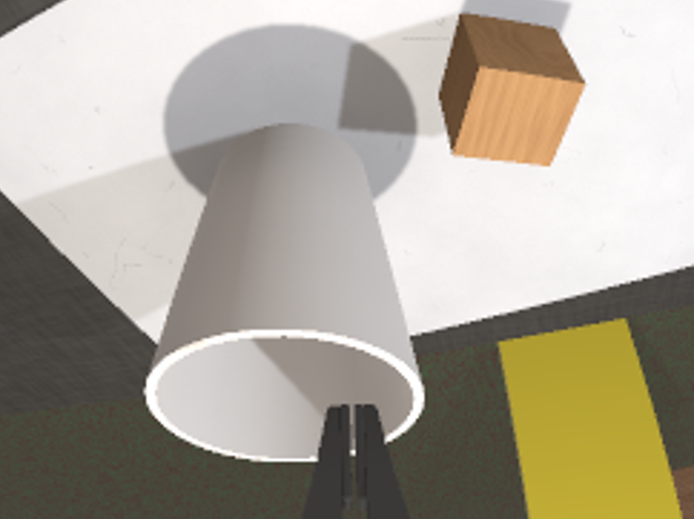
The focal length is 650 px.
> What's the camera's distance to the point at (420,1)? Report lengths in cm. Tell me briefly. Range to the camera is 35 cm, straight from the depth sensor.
Depth: 35 cm.
